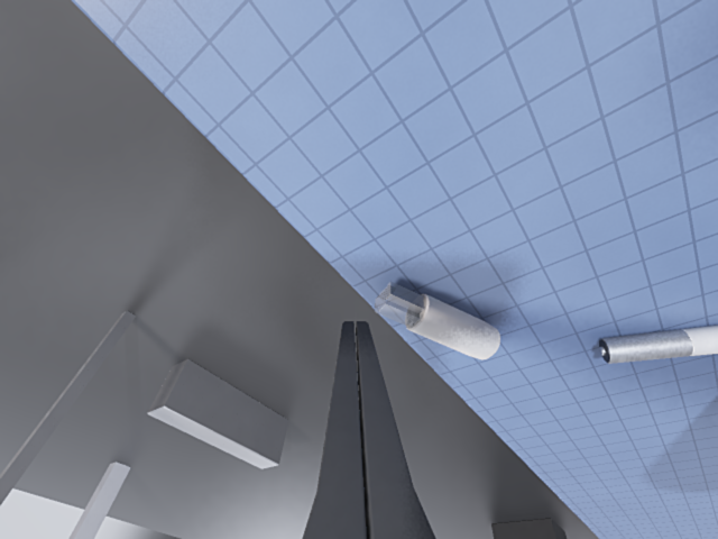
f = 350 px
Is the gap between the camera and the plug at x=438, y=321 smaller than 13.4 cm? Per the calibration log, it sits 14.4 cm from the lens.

No.

